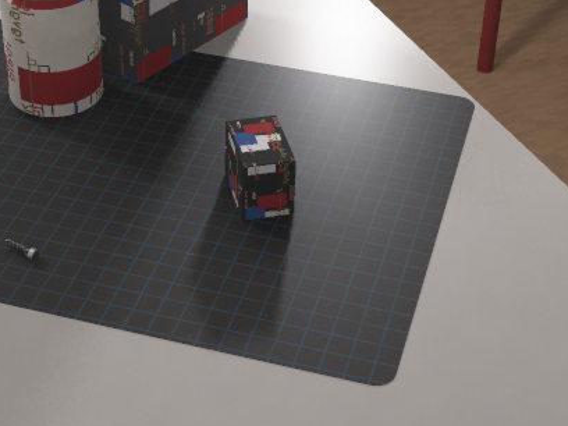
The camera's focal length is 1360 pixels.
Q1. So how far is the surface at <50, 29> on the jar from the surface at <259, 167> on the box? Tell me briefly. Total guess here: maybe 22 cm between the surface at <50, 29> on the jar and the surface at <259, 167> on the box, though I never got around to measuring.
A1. Roughly 21 cm.

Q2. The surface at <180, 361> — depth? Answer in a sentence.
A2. It's roughly 91 cm from the lens.

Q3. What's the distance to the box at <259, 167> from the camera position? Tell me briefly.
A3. 100 cm or so.

